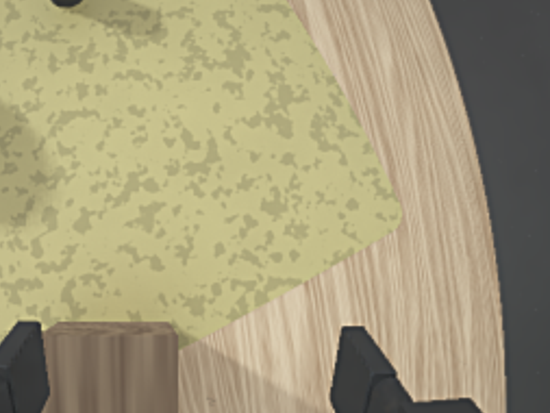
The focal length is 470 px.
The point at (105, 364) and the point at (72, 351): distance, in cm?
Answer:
1.3 centimeters
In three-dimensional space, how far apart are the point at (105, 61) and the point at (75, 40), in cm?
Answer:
2.2 centimeters
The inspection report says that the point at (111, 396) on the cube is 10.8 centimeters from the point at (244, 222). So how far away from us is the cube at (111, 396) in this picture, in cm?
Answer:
15.1 centimeters
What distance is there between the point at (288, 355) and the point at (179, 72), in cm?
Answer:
15.4 centimeters
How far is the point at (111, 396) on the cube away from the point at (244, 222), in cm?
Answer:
10.8 centimeters
